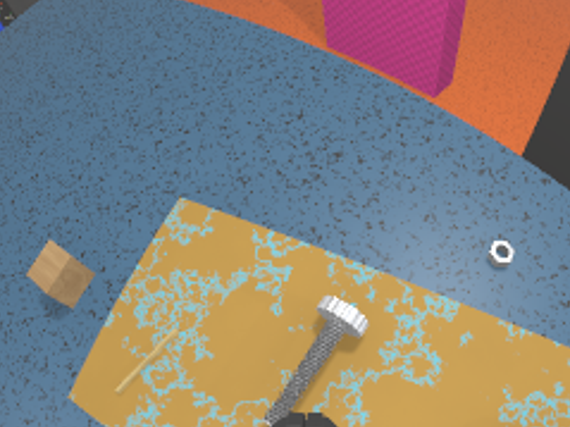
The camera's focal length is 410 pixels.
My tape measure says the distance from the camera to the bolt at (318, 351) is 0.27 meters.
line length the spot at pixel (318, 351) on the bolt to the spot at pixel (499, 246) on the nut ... 0.177 meters
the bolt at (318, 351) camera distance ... 0.27 meters
